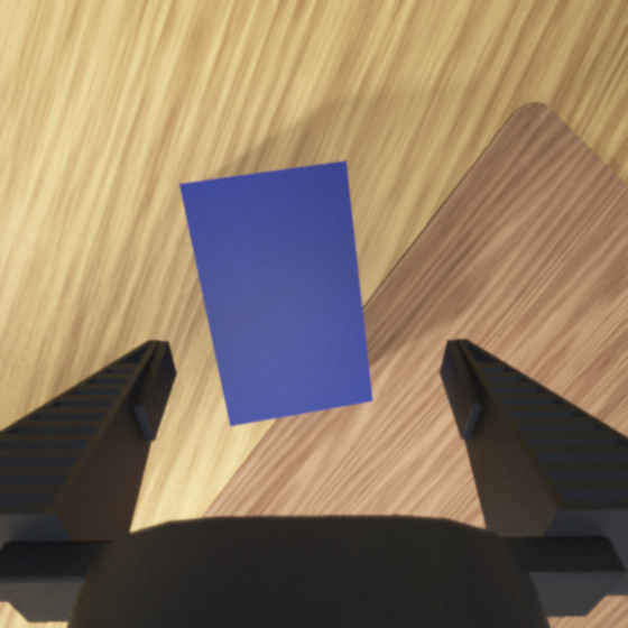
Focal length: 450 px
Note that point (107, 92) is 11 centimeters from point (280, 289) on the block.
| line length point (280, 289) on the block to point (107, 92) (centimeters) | 11 |
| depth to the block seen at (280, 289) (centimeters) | 18 |
